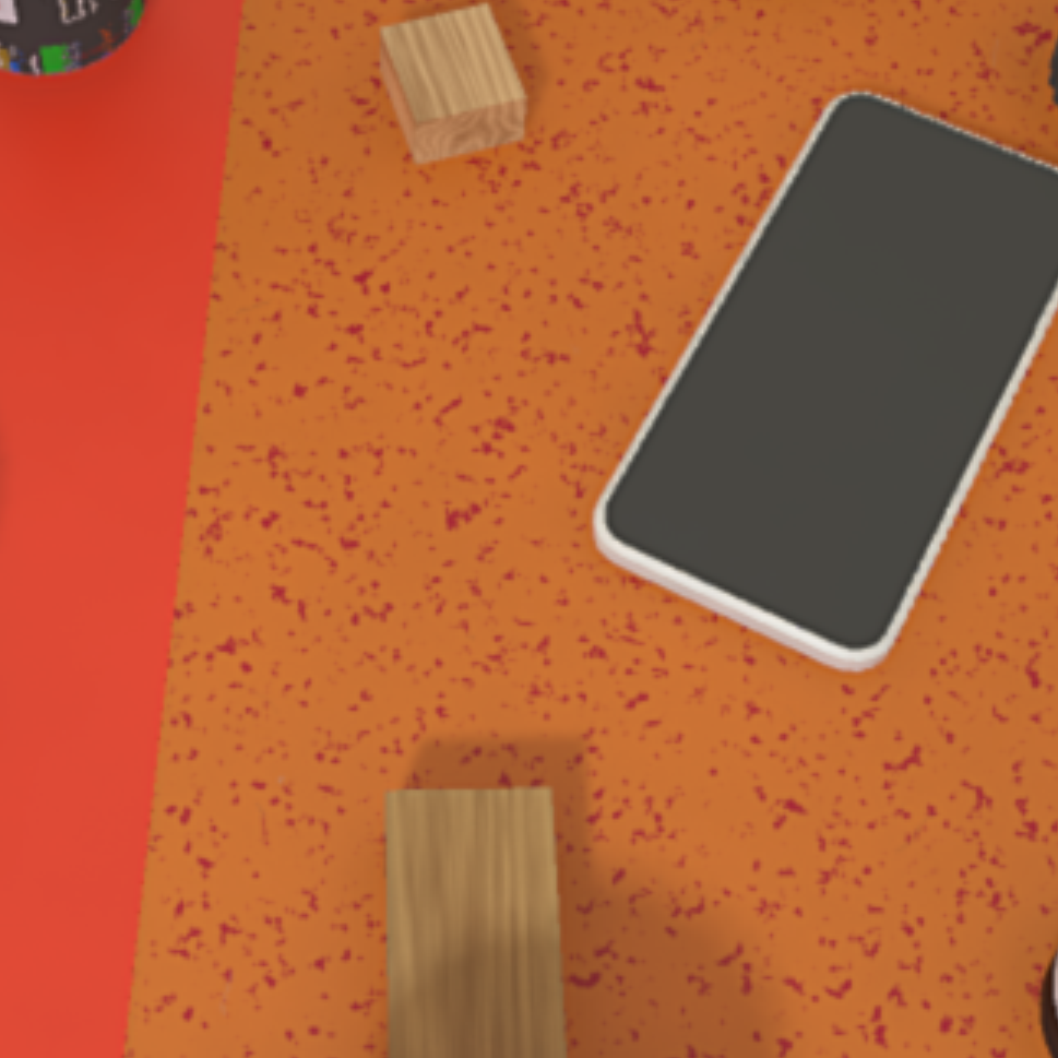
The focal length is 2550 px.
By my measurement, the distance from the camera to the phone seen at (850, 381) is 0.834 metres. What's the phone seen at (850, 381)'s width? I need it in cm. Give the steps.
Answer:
Distance: about 83.4 cm (from the question)
Edges: (716, 305), (991, 442)
Size in the image = sqrt((991 - 716)^2 + (442 - 305)^2) = 307 px
Actual size = distance * size in the image / focal length = 83.4 * 307 / 2550 = 10.0 cm
